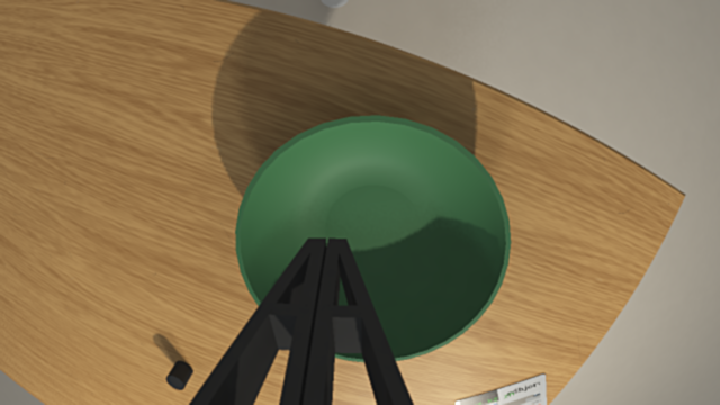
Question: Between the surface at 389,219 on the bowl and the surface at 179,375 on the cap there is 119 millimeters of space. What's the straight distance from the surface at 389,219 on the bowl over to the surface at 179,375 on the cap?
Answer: 119 millimeters

